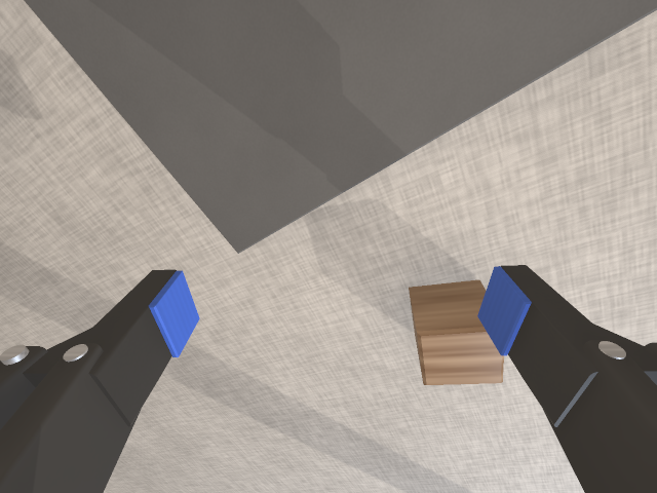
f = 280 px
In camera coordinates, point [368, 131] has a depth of 0.102 meters.
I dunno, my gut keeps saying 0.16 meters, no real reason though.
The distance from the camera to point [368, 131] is 0.102 meters.
